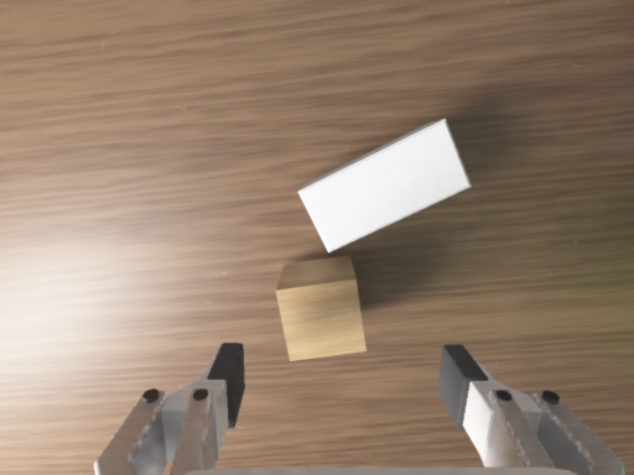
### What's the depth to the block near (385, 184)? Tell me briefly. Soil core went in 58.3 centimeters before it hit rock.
15.1 centimeters, roughly.

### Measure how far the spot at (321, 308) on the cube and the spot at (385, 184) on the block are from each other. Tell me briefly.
About 6.3 centimeters.

